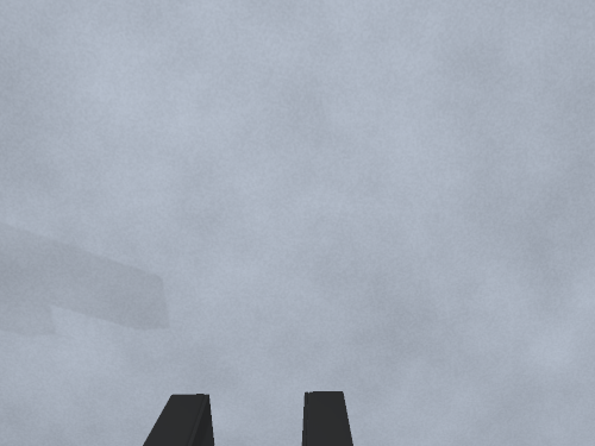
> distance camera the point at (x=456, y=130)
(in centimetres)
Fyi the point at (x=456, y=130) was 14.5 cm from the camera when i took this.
14.5 cm.
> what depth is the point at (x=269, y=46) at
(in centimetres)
14 cm.
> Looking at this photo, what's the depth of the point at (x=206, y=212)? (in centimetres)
15.2 cm.
